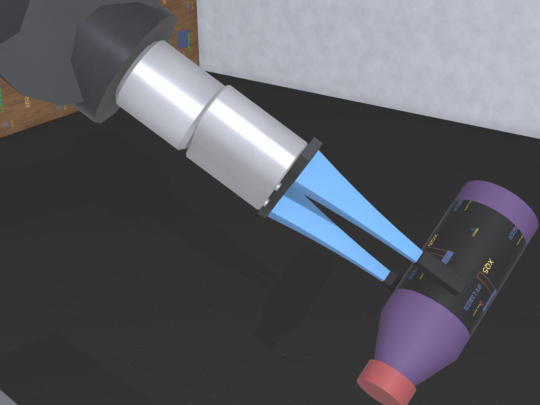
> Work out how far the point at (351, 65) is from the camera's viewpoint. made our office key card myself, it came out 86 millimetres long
3707 millimetres.
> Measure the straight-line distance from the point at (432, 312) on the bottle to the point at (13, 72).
255 millimetres.
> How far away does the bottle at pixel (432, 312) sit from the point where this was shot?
511 millimetres.
